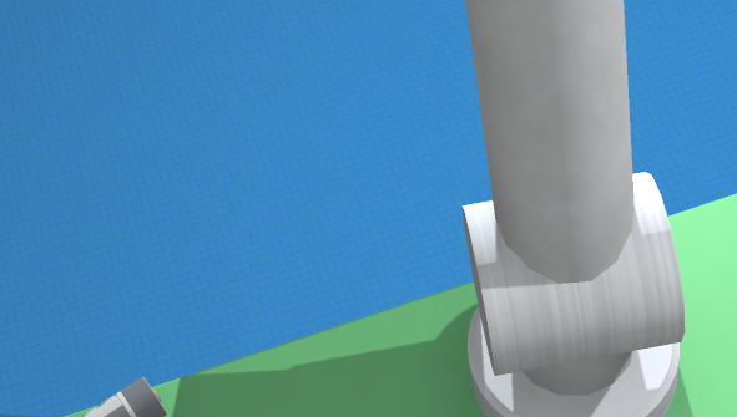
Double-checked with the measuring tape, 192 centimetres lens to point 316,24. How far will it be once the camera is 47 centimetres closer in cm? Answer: 145 centimetres
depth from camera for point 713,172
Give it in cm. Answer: Approx. 174 centimetres
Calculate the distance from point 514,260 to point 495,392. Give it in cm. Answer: Approx. 12 centimetres
